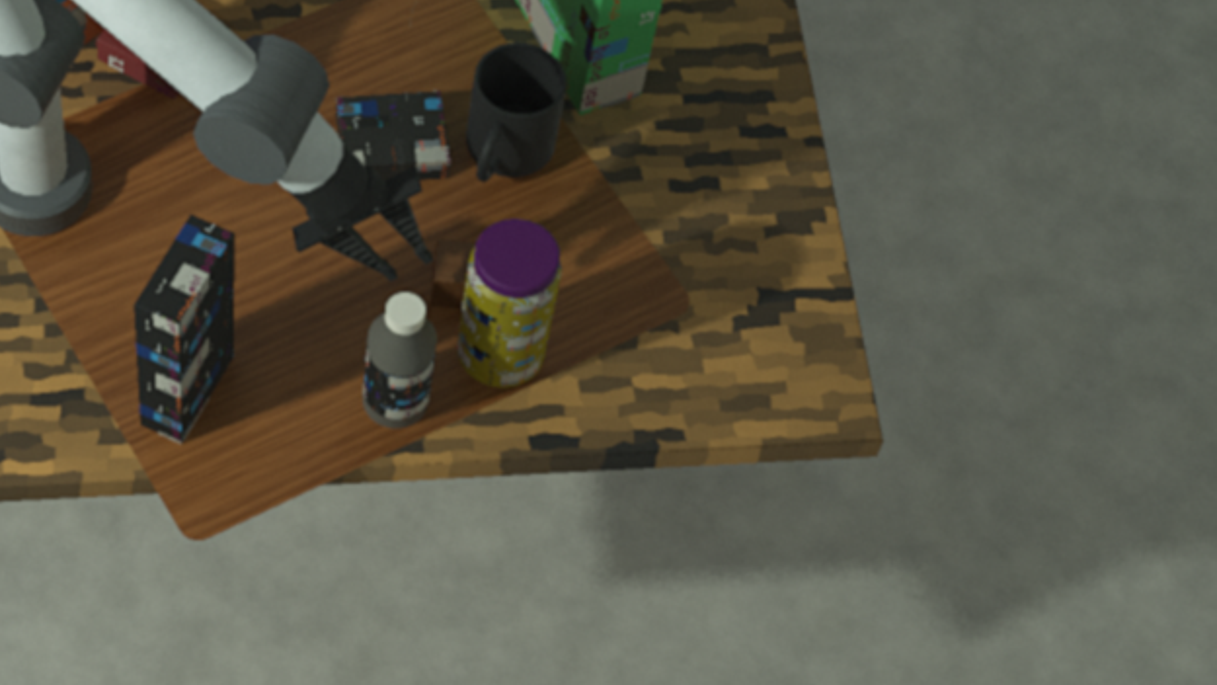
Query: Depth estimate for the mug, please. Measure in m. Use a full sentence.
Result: Along the camera's viewing axis, the mug is 2.35 metres out.
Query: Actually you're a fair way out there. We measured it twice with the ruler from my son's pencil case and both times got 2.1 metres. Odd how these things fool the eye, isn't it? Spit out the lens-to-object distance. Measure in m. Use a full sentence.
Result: The mug is at a depth of 2.1 metres.
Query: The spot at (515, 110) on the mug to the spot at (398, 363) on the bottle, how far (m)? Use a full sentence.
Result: A string stretched from the spot at (515, 110) on the mug to the spot at (398, 363) on the bottle would measure 0.31 metres.
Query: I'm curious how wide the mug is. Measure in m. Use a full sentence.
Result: For the mug, the width is 0.07 metres.
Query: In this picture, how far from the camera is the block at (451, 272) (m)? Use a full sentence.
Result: The distance between the lens and the block at (451, 272) is 1.99 metres.
